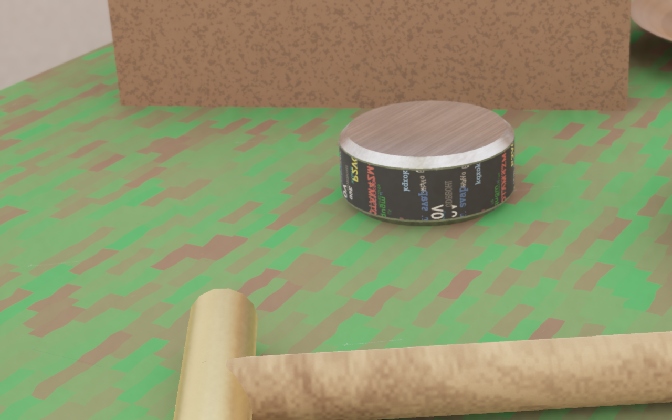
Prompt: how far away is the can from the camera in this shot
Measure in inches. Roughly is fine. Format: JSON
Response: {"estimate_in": 23}

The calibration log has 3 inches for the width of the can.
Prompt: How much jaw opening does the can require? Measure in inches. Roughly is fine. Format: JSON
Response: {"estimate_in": 3}

